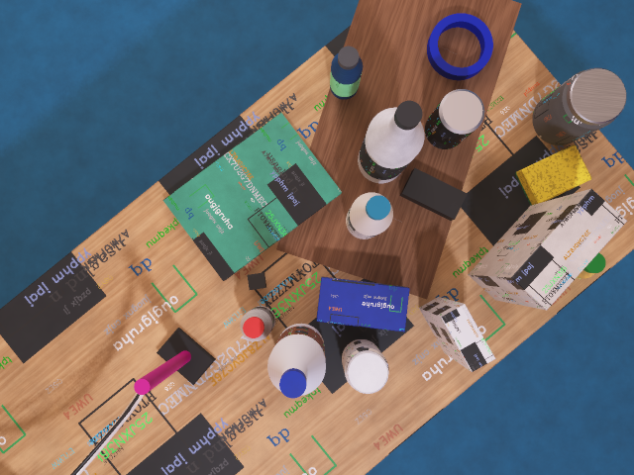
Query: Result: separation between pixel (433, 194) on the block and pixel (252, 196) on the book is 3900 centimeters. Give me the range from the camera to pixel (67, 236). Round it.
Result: It's roughly 163 centimeters from the lens.
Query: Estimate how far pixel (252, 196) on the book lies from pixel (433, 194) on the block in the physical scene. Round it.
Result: Roughly 29 centimeters. The 3900 centimeters figure must have the wrong number or unit.
